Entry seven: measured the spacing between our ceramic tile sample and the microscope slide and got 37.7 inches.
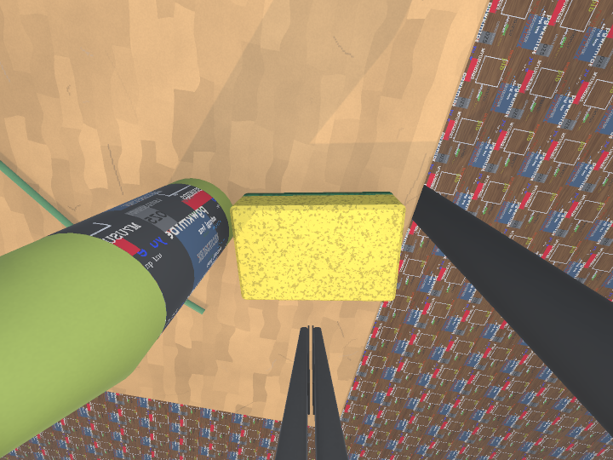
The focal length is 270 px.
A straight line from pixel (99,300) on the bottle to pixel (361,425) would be 70.3 inches long.
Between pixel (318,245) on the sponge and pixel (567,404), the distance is 77 inches.
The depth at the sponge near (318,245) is 5.6 inches.
